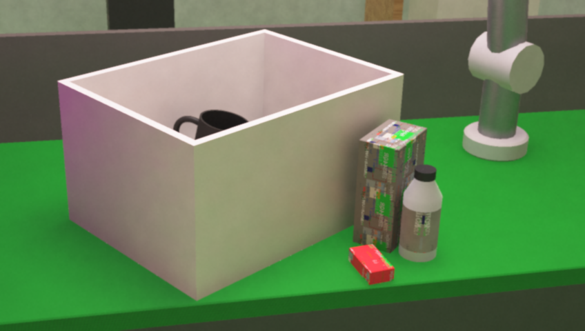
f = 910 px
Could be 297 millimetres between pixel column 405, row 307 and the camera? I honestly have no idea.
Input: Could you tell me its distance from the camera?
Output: 2143 millimetres.
